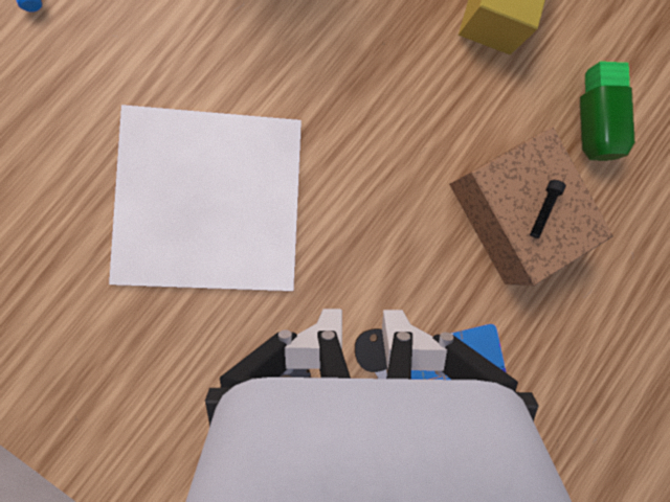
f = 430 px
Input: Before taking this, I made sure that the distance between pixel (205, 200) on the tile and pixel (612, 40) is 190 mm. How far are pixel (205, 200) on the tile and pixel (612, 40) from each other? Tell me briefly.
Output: As the crow flies, pixel (205, 200) on the tile to pixel (612, 40) is 190 mm.
